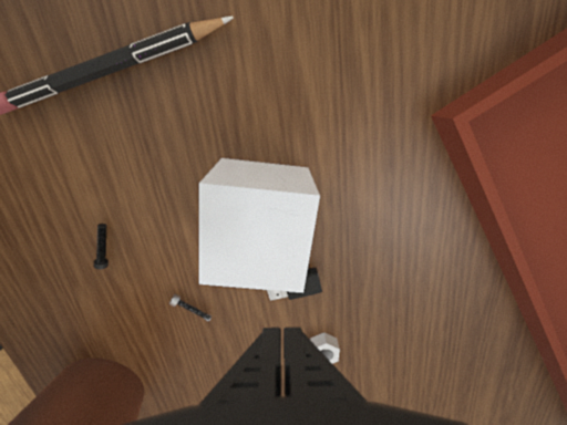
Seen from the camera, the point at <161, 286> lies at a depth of 187 millimetres.
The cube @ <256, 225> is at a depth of 119 millimetres.
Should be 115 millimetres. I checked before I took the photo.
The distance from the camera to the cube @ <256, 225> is 115 millimetres.
